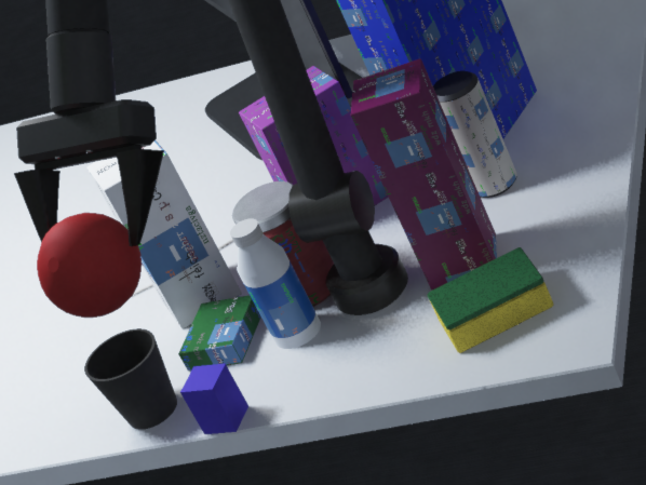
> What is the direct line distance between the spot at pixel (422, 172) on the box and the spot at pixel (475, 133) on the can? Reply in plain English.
Straight-line distance, the spot at pixel (422, 172) on the box to the spot at pixel (475, 133) on the can: 0.15 meters.
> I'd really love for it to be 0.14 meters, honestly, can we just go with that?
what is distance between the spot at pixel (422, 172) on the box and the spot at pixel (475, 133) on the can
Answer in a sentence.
Between the spot at pixel (422, 172) on the box and the spot at pixel (475, 133) on the can, the distance is 0.15 meters.
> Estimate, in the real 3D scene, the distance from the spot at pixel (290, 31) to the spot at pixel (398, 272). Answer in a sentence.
Between the spot at pixel (290, 31) and the spot at pixel (398, 272), the distance is 0.28 meters.
